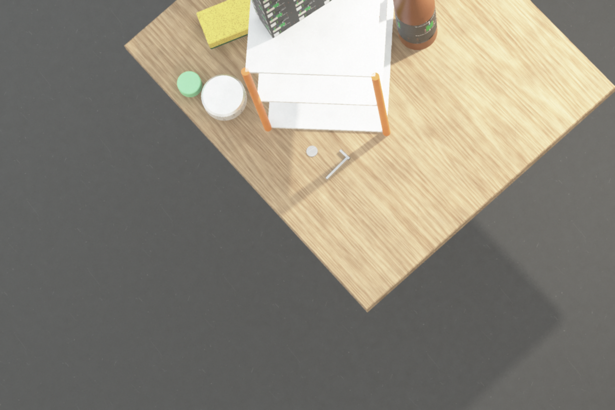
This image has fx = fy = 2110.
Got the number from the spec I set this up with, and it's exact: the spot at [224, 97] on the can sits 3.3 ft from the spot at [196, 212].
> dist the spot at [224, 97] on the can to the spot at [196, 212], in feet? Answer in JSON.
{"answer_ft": 3.3}
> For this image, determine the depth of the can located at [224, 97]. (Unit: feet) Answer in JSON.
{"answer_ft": 16.7}
